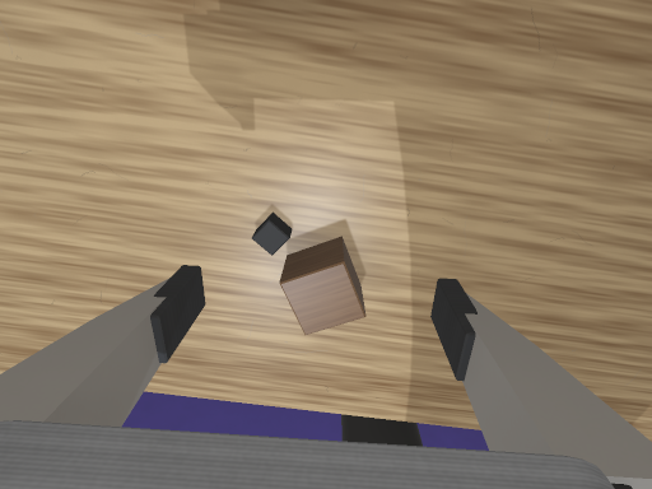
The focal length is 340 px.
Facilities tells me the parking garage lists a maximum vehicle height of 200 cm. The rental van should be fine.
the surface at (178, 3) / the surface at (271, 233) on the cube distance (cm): 14.8
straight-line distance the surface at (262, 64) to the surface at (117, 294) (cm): 21.4
